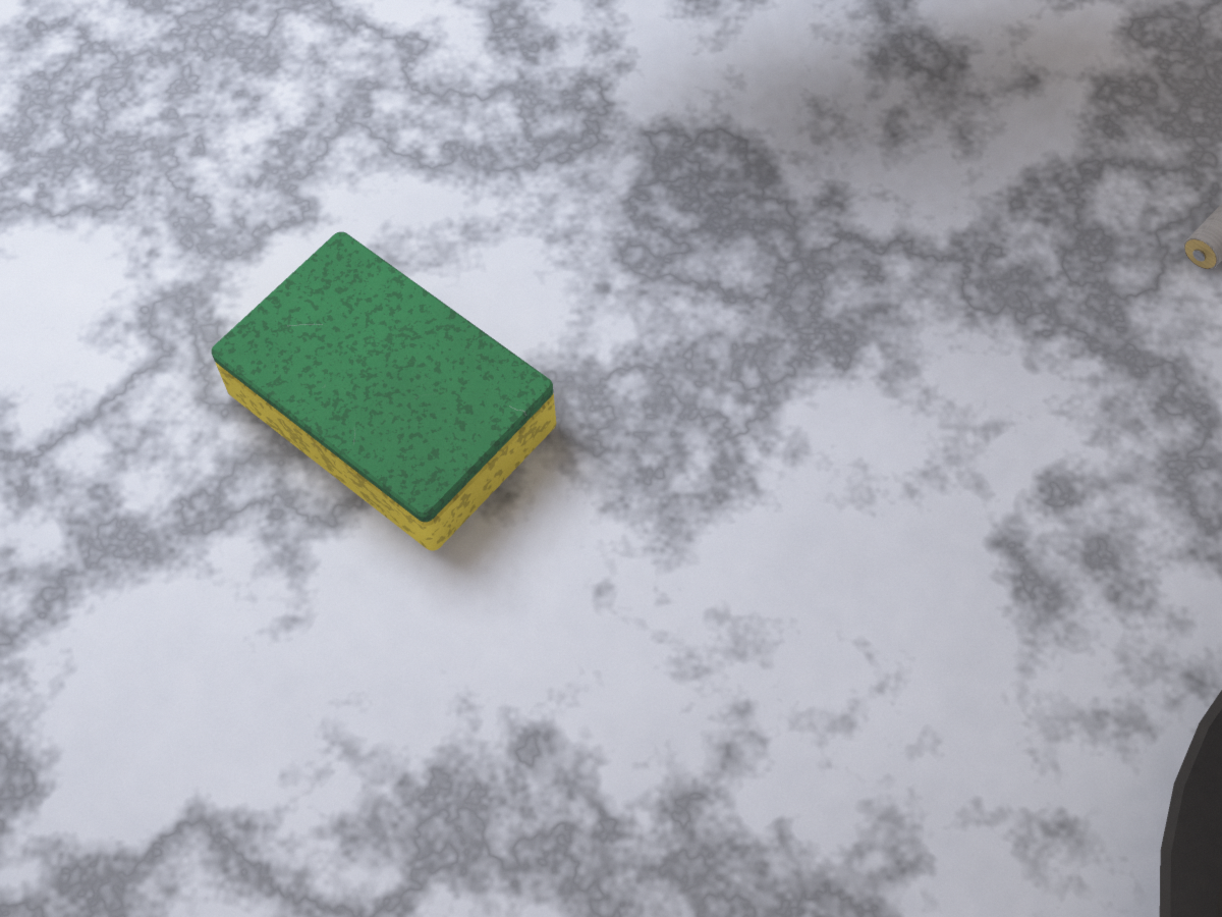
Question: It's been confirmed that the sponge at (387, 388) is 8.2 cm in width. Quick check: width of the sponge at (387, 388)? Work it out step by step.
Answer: Real size = 8.2 cm (your figure)
No estimate is needed, so the answer is 8.2 cm.
